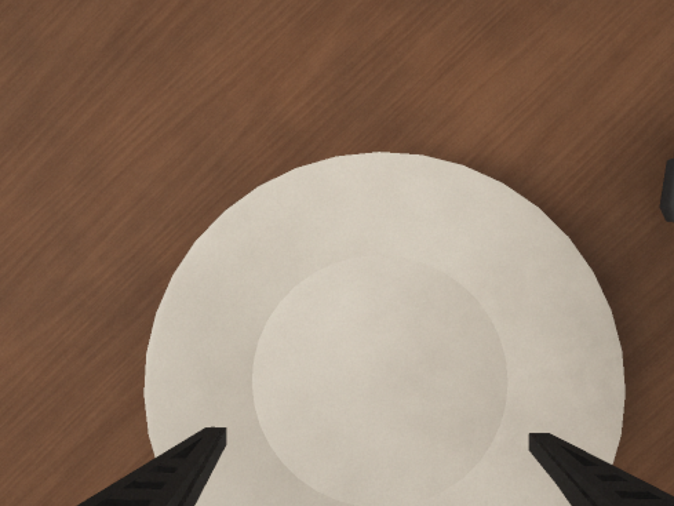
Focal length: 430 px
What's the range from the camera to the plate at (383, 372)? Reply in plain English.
19.5 cm or so.
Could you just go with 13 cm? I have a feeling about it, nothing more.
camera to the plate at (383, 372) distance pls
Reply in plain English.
It's about 19.5 cm away.
